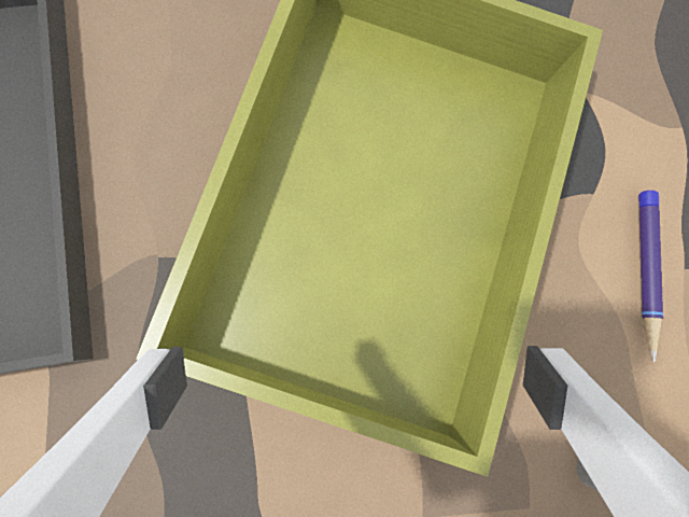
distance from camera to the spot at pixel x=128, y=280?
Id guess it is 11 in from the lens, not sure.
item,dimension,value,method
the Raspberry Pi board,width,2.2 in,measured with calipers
9.4 in
